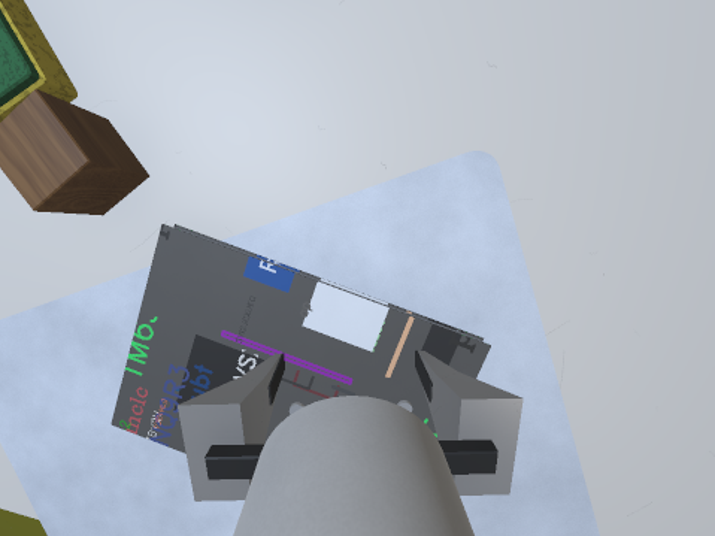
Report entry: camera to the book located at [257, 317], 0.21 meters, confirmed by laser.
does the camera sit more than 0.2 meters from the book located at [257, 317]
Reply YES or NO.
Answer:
YES
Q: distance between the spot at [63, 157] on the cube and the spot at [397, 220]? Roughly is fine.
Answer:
0.2 meters
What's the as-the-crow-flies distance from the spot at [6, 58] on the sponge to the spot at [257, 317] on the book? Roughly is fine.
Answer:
0.22 meters
